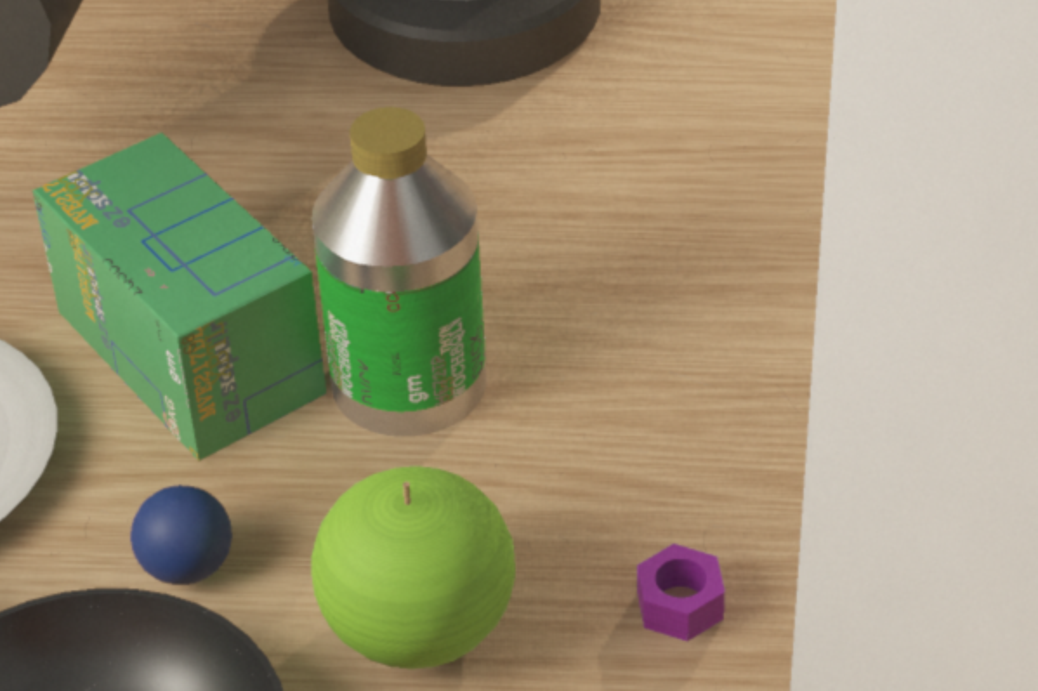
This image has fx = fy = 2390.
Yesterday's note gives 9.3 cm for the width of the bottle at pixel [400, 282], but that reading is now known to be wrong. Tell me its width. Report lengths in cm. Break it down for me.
Depth ≈ 98.2 cm
Edges: (320, 277), (479, 266)
Size in the image = √((479 − 320)² + (277 − 266)²) = 159 px
True size = depth × size in the image / focal length = 98.2 × 159 / 2390 = 6.5 cm
